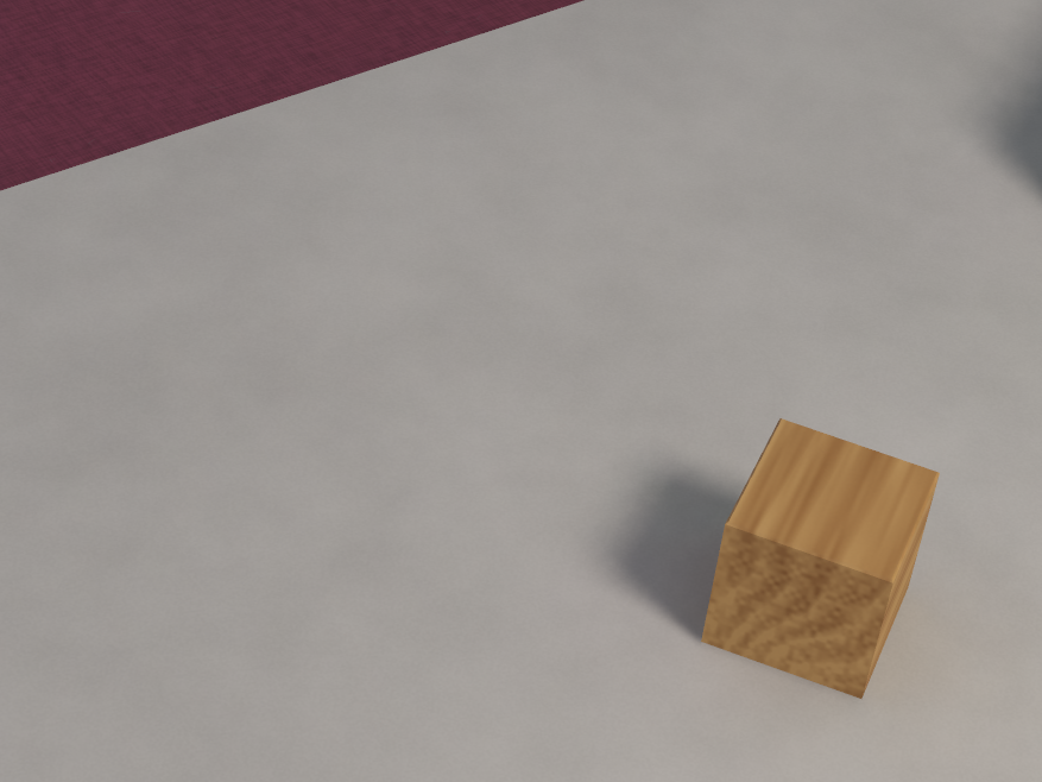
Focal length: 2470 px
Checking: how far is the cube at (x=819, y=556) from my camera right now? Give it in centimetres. 53.5 cm
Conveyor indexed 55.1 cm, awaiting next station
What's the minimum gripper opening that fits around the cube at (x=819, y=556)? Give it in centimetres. 4.4 cm
